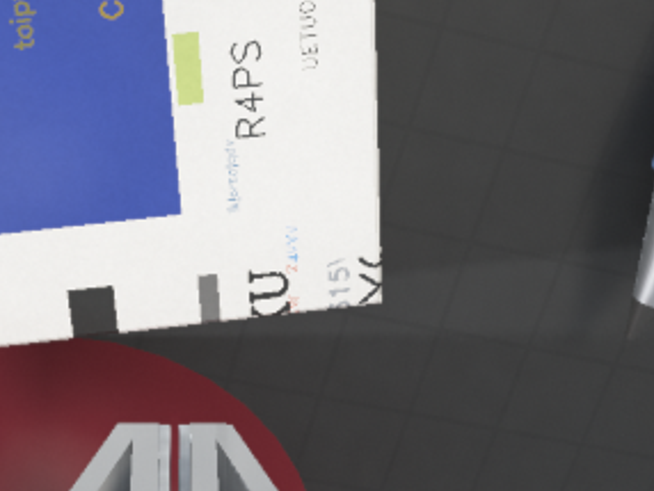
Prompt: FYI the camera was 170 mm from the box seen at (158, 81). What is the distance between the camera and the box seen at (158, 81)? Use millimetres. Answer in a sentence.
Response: The range from the camera to the box seen at (158, 81) is 170 mm.

